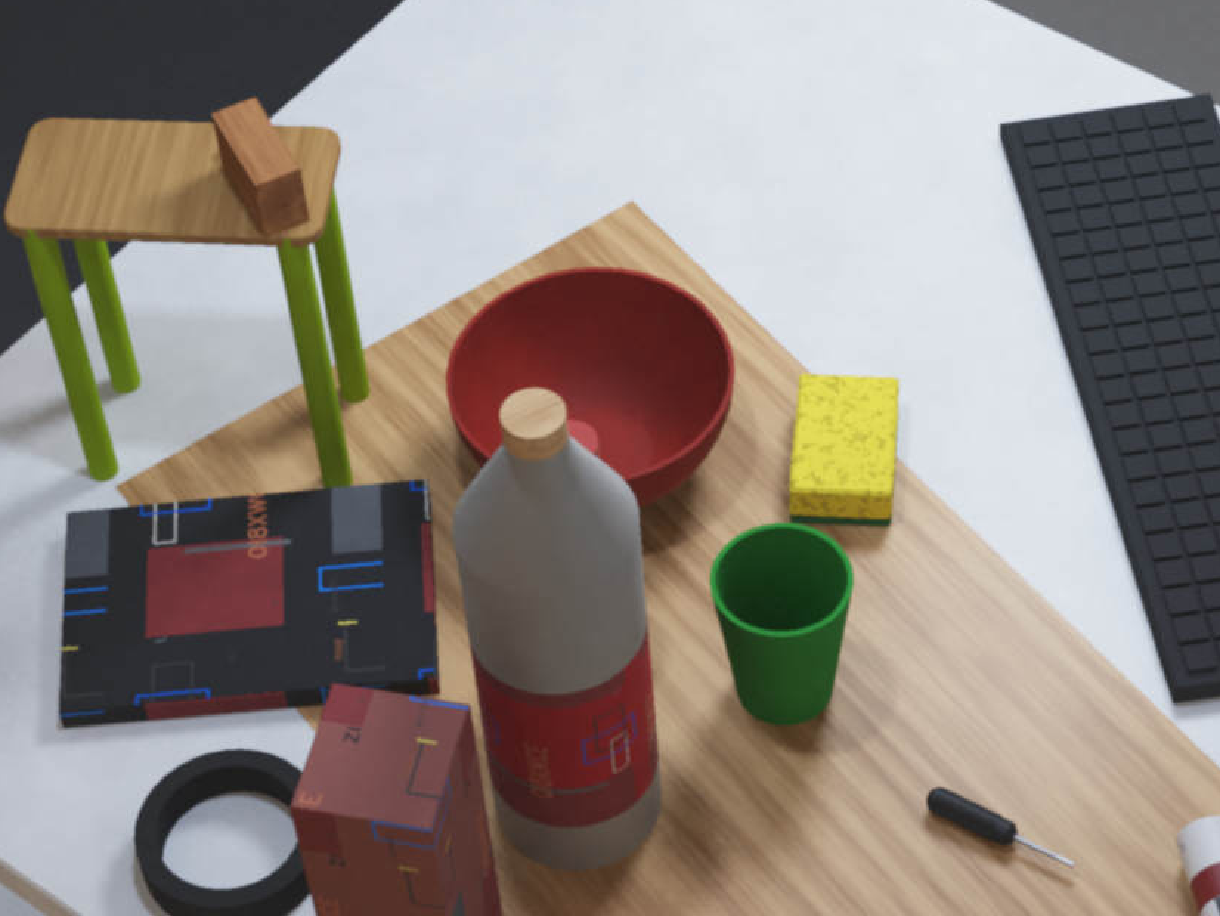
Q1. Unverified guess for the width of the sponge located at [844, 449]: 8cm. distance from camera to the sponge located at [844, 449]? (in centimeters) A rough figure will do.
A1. 183cm.

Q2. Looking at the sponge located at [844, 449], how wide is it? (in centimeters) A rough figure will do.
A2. 6cm.

